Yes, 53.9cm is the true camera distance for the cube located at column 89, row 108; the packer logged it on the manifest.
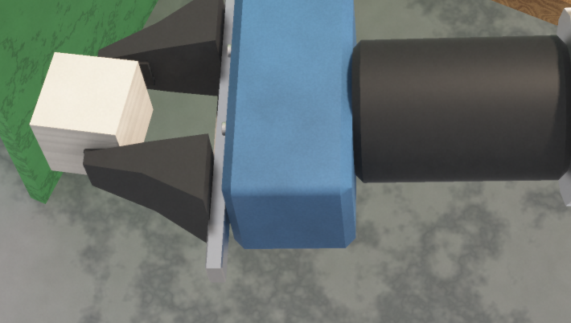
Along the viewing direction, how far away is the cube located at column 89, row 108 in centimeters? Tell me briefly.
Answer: You said it's 53.9cm.
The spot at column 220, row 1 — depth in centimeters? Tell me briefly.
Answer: Depth: 56.7cm.
